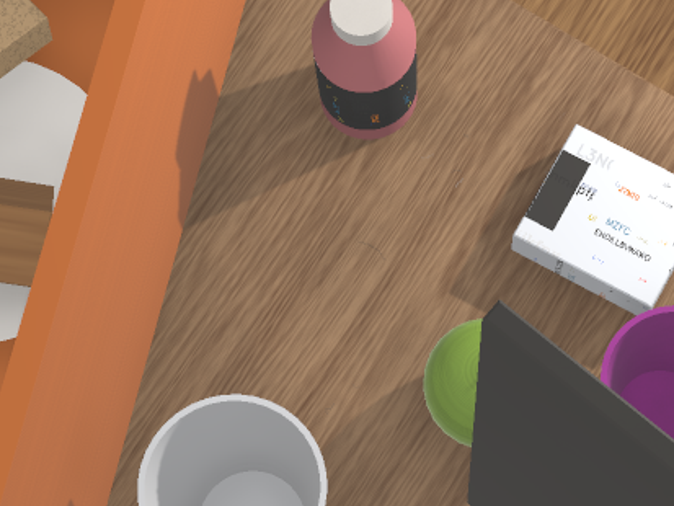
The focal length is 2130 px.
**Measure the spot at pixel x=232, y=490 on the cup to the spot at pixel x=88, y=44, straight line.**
255 millimetres

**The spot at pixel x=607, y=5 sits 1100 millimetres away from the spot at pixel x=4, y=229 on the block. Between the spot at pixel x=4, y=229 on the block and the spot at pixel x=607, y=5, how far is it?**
1100 millimetres

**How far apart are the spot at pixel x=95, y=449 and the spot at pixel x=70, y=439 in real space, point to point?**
54 millimetres

